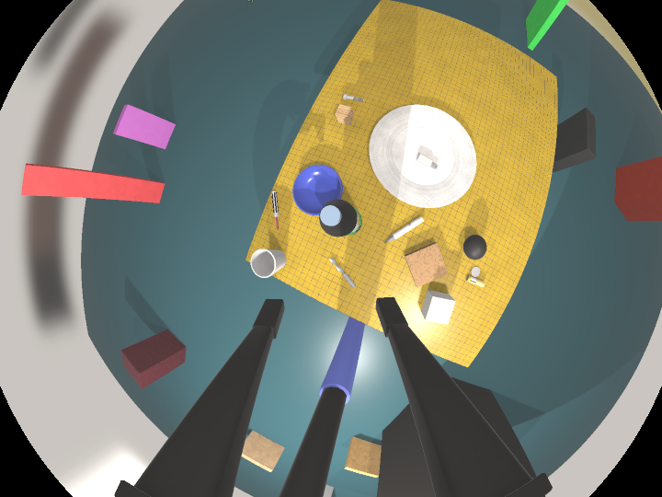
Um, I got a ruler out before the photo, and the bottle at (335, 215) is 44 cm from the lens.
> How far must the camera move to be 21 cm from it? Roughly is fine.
23 cm.
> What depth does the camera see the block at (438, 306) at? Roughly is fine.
58 cm.
